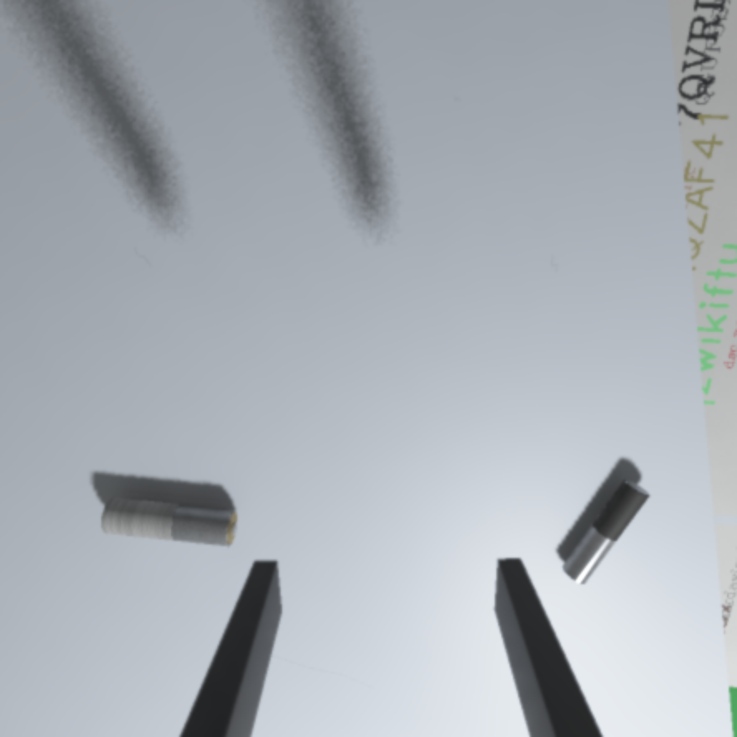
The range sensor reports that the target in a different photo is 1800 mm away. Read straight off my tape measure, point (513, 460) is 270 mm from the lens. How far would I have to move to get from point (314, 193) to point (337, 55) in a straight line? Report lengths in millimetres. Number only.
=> 55
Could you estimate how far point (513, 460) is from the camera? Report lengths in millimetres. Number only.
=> 270
